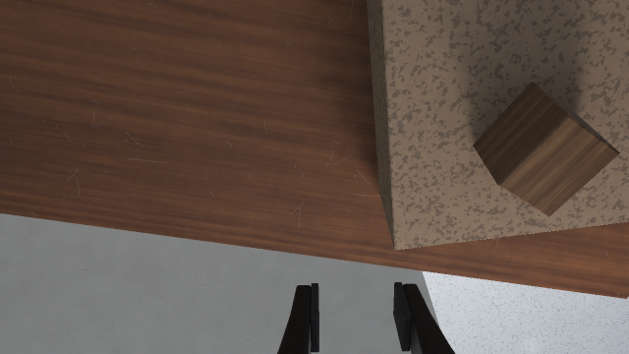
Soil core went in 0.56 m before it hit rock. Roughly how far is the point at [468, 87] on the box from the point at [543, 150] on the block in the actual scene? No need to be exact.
~0.05 m
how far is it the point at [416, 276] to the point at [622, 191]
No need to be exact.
~0.65 m
